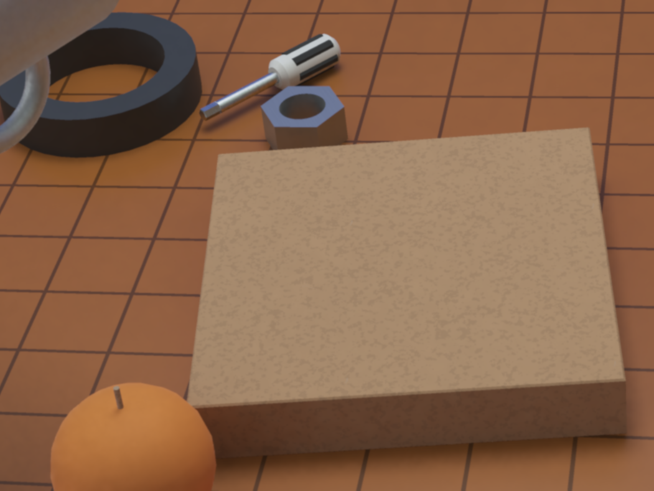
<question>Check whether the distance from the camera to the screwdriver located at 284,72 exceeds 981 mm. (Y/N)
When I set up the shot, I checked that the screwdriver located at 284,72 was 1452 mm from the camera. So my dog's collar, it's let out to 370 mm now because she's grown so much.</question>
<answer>Y.</answer>
